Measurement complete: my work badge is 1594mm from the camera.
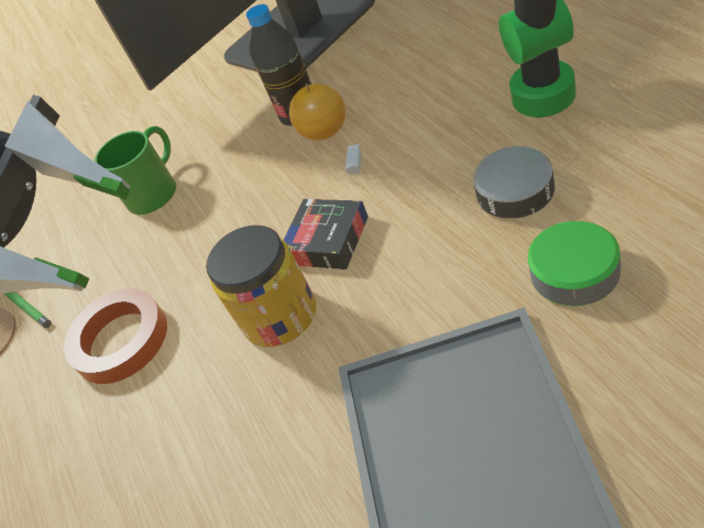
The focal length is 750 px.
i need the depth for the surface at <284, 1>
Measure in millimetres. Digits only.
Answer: 1115
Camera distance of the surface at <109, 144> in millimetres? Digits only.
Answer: 987
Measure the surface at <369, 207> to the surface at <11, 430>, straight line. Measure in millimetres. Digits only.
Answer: 468
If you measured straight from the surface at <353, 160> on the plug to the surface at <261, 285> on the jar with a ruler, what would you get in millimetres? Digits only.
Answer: 274
